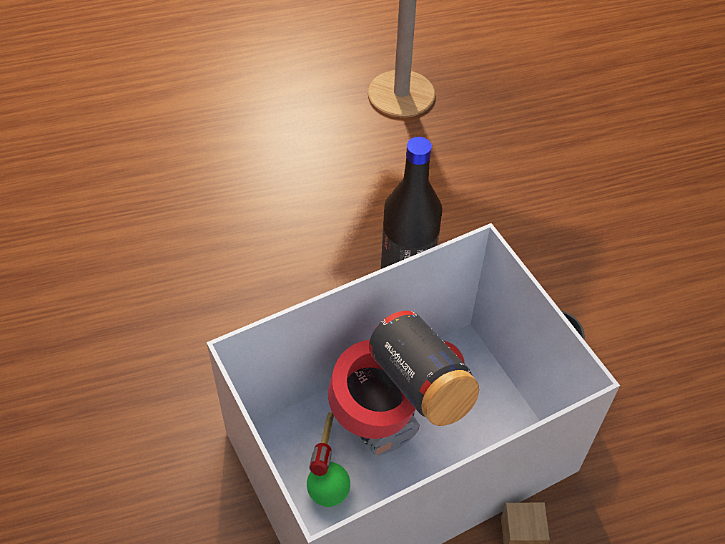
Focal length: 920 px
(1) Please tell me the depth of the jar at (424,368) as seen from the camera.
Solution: 101.2 centimeters
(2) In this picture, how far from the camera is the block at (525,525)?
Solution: 109.6 centimeters
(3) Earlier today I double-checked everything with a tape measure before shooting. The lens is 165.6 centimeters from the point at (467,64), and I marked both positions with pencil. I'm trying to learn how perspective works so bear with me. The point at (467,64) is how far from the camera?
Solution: 165.6 centimeters
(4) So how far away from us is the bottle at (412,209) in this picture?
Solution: 116.8 centimeters
